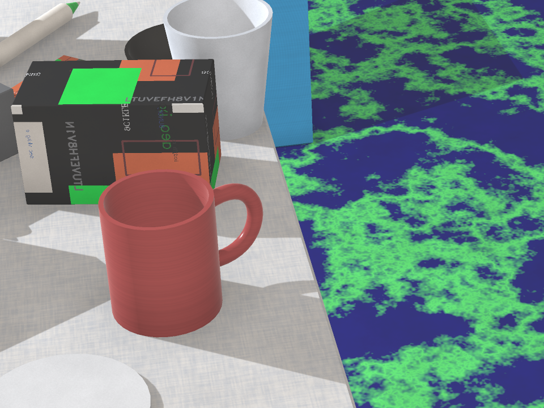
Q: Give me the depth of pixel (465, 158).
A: 243.8 centimeters.
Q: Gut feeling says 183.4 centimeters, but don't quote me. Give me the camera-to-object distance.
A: 243.8 centimeters.
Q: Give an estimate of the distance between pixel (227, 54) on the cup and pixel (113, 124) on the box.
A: 10.5 centimeters.
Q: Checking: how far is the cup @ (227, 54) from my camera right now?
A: 100.2 centimeters.
